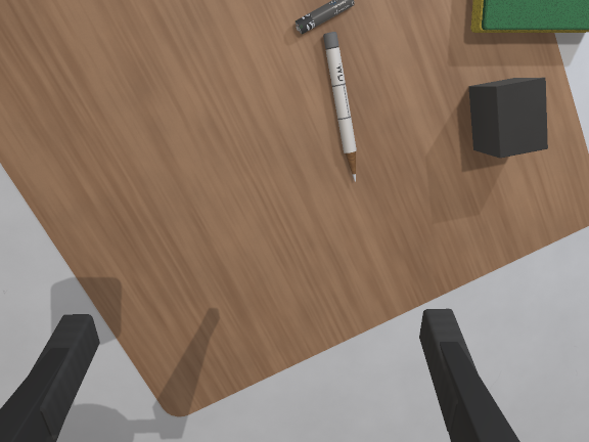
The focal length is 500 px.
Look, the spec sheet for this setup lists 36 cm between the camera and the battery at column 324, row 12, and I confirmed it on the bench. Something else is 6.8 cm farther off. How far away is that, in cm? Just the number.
42.8
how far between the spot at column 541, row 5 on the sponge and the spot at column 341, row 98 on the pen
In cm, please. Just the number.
15.6
